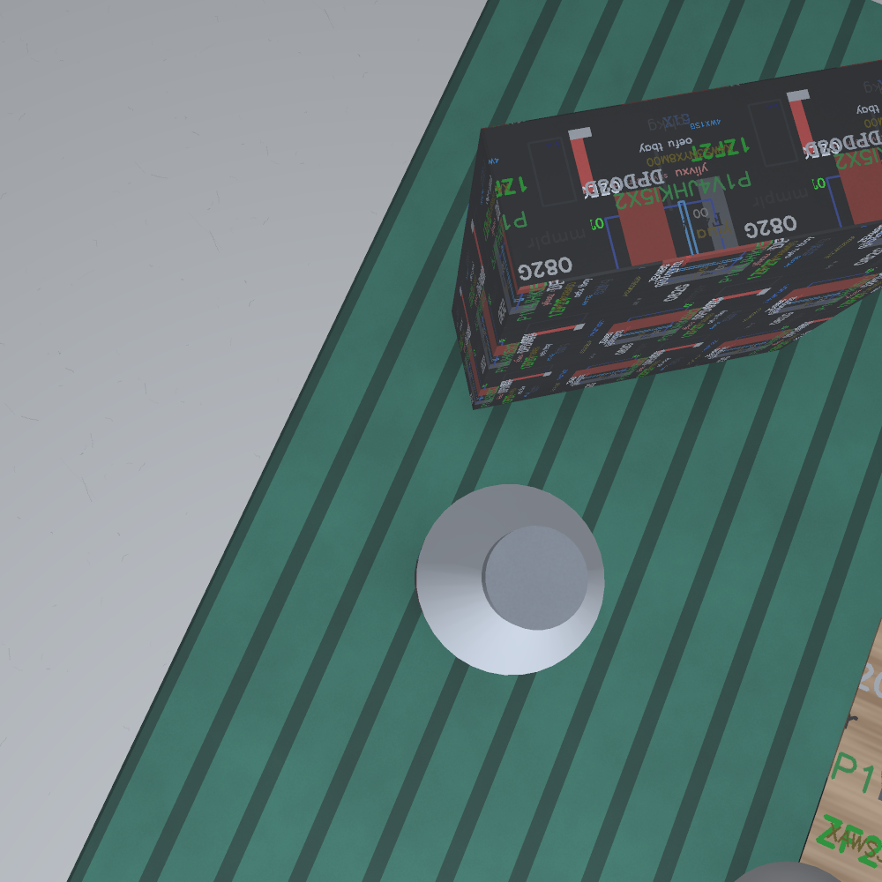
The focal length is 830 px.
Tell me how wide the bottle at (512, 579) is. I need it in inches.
2.6 inches
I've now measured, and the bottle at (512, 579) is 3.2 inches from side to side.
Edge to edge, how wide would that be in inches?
3.2 inches
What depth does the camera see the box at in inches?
13 inches
